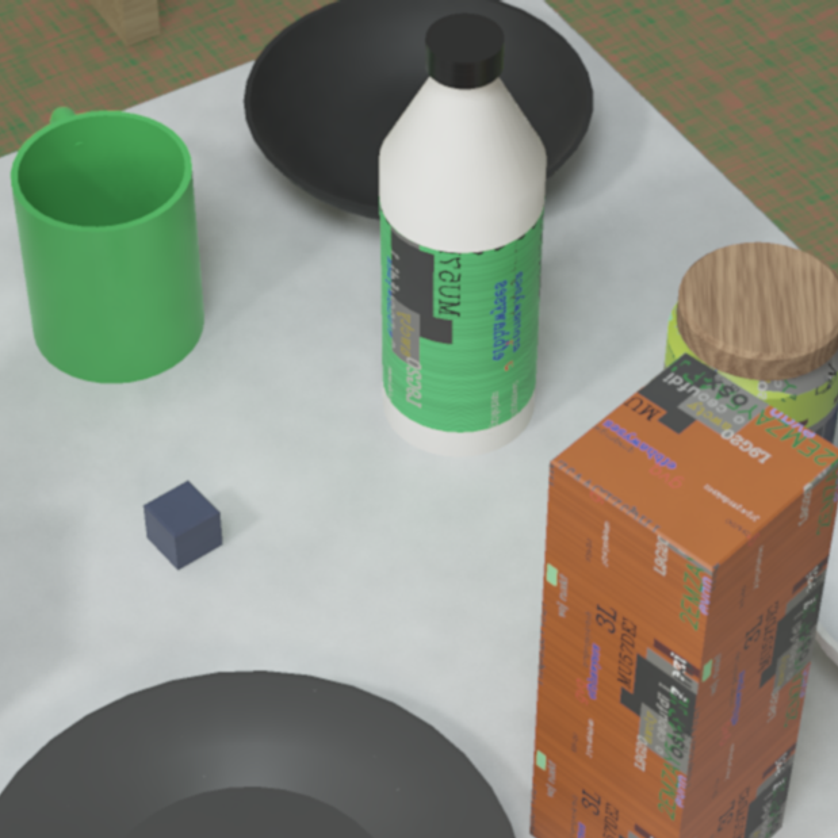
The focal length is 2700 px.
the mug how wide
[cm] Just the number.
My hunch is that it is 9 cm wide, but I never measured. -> 7.5
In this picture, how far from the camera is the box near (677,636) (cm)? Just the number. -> 86.8
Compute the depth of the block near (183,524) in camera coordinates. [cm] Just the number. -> 109.8
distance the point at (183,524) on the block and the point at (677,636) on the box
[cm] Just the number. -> 28.9
